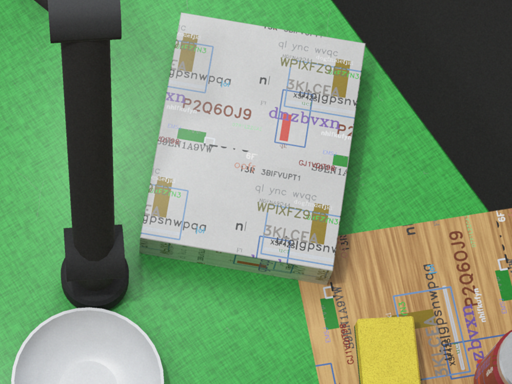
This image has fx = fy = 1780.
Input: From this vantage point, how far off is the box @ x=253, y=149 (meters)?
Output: 1.91 metres.
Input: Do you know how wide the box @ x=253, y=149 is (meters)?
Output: 0.2 metres.
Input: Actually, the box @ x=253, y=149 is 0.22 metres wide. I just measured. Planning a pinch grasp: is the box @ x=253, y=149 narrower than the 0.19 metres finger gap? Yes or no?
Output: No.
